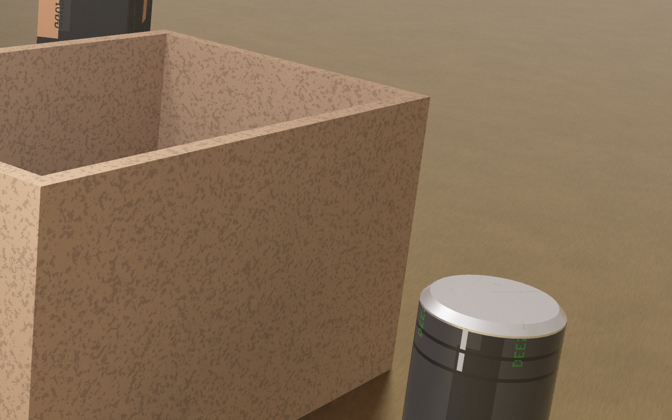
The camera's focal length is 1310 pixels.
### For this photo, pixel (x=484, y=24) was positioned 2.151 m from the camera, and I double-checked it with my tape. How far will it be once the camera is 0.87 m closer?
1.281 m

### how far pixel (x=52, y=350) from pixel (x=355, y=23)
About 1.518 m

